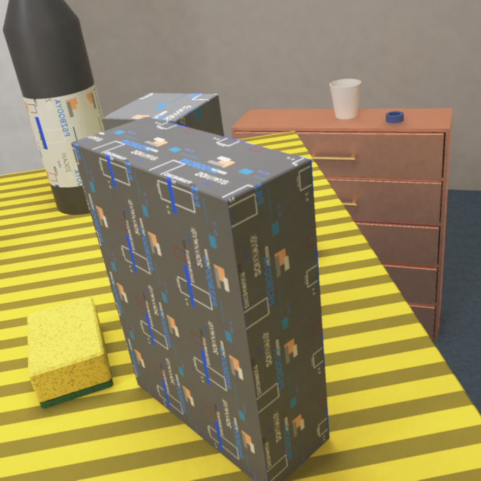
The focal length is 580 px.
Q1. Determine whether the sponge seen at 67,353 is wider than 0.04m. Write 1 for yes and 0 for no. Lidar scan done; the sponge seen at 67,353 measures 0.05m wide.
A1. 1

